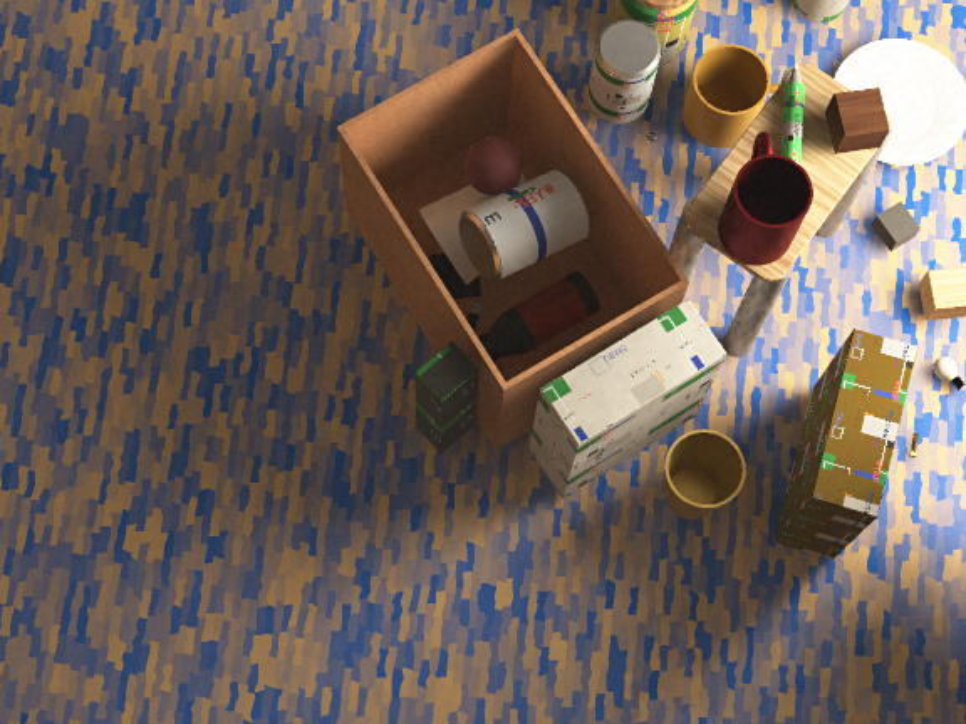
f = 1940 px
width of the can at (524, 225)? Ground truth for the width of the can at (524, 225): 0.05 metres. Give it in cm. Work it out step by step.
True size ≈ 5.0 cm (given)
So the width is 5.0 cm.
